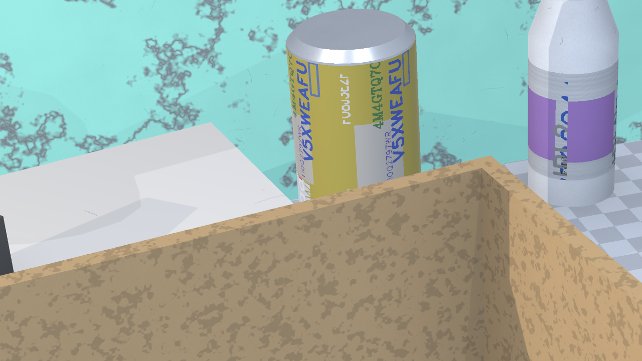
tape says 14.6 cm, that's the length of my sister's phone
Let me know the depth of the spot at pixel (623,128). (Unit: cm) The spot at pixel (623,128) sits about 101.2 cm away.
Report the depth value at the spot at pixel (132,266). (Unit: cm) It's roughly 36.8 cm from the lens.
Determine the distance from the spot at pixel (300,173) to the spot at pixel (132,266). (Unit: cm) Roughly 24.6 cm in a straight line.
